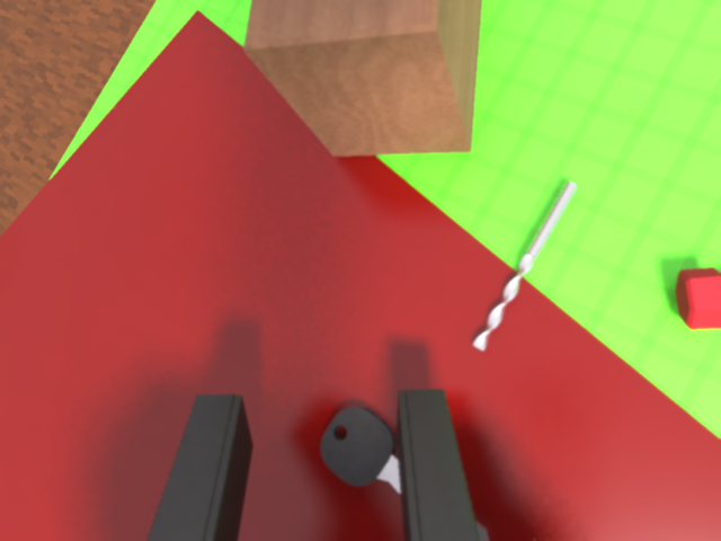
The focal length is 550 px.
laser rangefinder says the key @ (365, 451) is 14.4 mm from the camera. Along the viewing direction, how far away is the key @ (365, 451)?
I think there's been a mix-up: it looks like 14.4 centimetres, not 14.4 mm.

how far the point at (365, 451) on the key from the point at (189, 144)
Around 11.8 centimetres.

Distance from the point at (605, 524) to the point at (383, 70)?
Around 11.5 centimetres.

